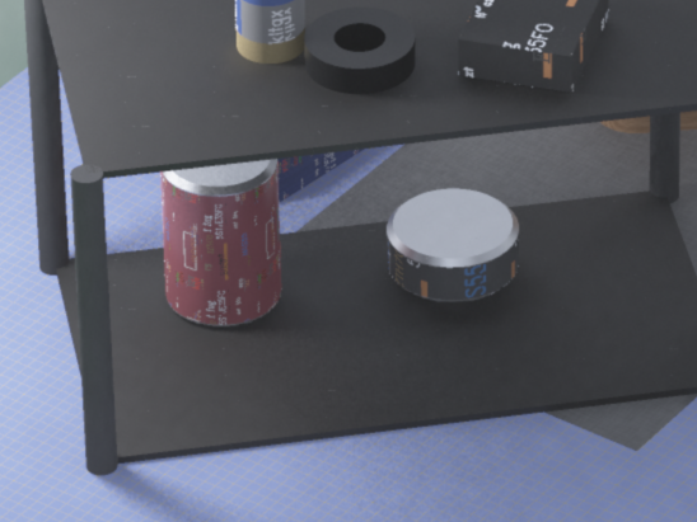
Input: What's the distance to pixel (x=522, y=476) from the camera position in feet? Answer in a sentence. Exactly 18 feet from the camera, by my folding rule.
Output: You said it's 18 feet.
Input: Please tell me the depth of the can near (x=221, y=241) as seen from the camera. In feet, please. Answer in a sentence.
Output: The camera is 18.4 feet from the can near (x=221, y=241).
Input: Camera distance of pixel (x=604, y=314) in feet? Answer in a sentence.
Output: The depth is 18.6 feet.
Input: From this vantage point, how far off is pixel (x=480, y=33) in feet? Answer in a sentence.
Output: It's 17.8 feet away.
